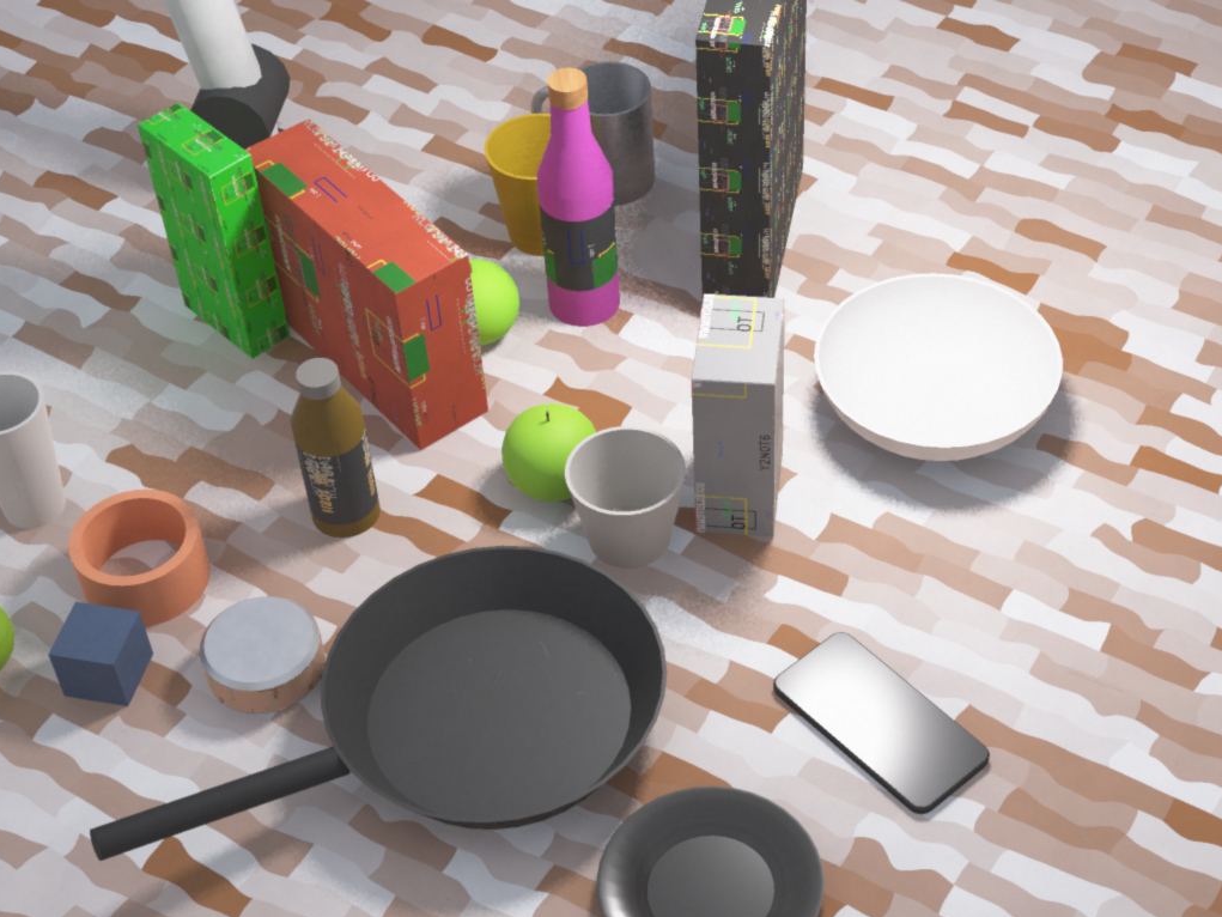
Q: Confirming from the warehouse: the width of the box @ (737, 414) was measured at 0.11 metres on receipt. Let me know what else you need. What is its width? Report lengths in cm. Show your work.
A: Physical size: about 11.0 cm, as given
So the width is 11.0 cm.
